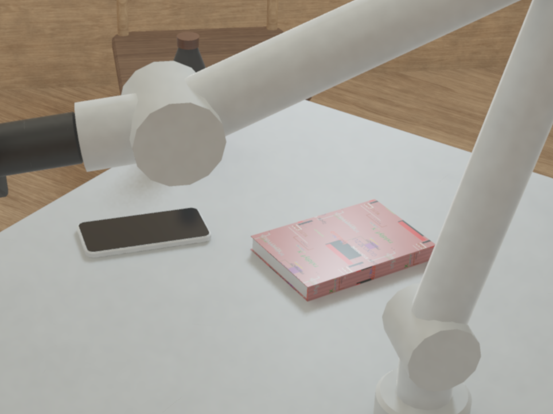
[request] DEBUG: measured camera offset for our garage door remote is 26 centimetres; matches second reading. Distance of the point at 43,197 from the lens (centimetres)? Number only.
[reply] 330.1
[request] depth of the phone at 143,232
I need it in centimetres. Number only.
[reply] 147.8
